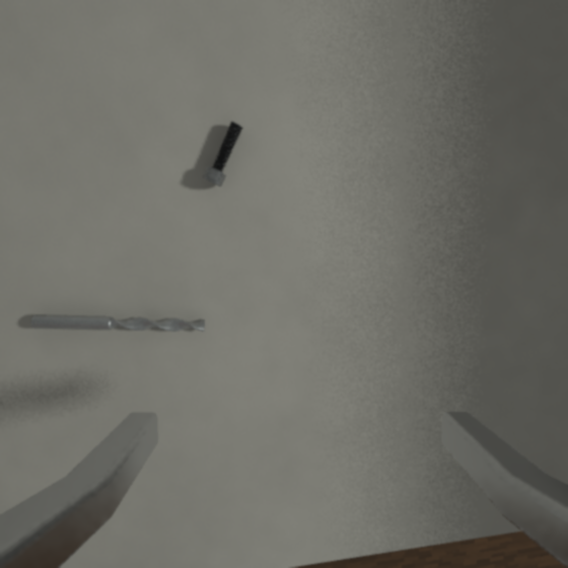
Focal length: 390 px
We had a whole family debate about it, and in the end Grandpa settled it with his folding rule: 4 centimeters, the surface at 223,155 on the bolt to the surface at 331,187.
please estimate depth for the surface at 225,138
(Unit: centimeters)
about 13.2 centimeters
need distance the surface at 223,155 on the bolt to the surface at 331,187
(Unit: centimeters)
4 centimeters
